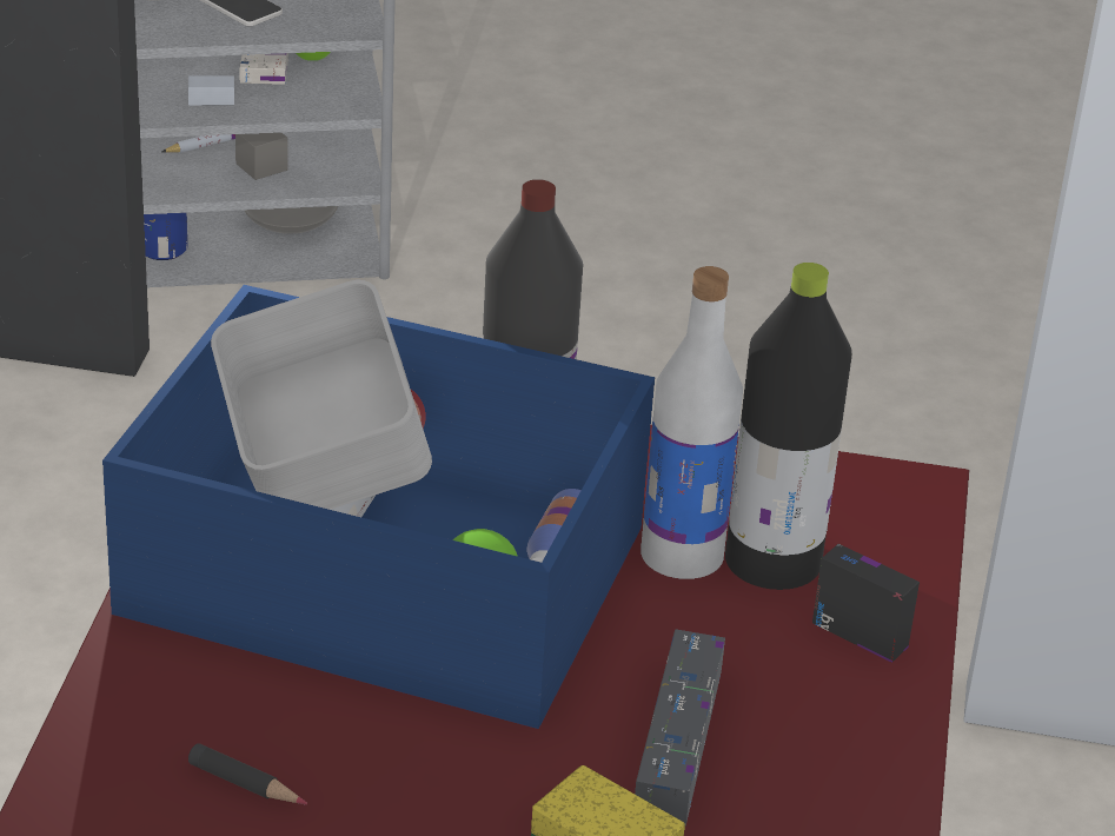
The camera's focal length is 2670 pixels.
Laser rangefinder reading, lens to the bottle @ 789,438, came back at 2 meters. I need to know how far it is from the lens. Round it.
2 meters
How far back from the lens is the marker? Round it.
approx. 1.9 meters
